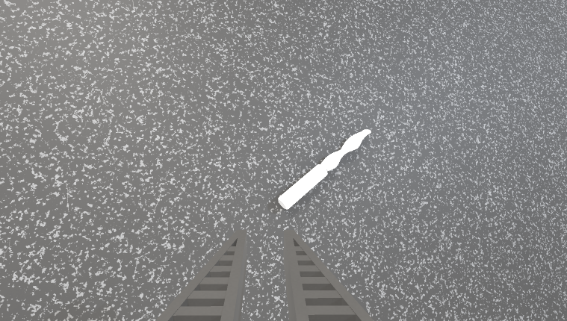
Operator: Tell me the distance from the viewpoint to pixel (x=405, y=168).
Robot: ~24.9 cm.
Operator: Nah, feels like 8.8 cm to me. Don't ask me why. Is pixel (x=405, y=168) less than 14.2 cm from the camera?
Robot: No.
